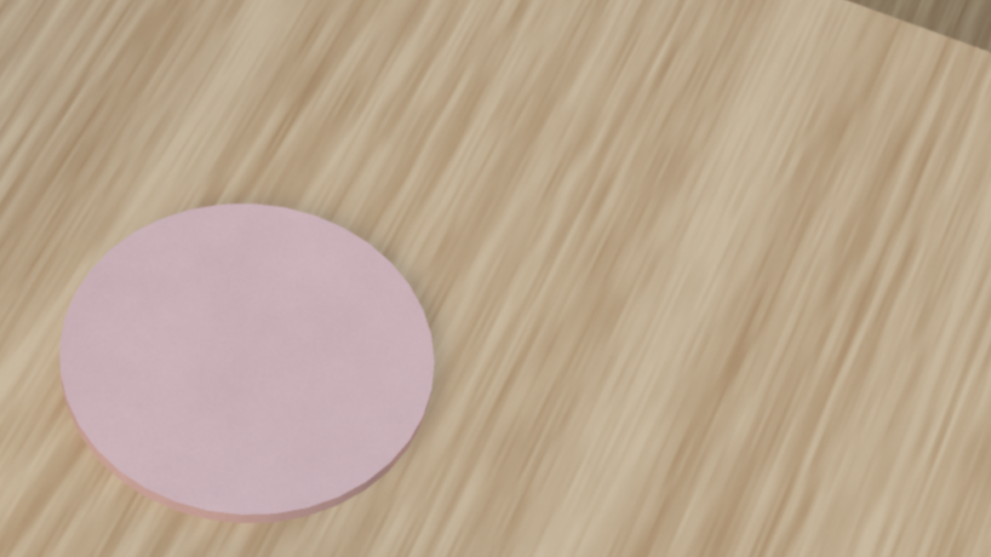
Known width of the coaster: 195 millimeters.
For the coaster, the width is 195 millimeters.
